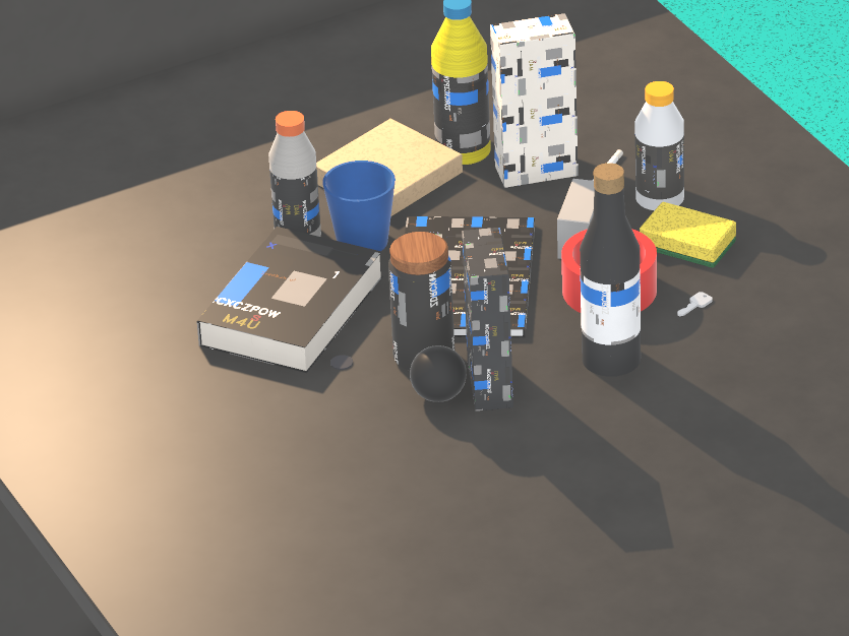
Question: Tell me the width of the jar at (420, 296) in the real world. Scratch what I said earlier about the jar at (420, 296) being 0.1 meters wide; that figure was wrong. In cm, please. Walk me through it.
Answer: Depth ~ 393.3 cm
Opposite edges: (391, 302), (452, 299)
Size in pixels = sqrt((452 - 391)**2 + (302 - 299)**2) = 61 px
Focal length ~ 3930 px
True size = depth * size in pixels / focal length = 393.3 * 61 / 3930 = 6.1 cm
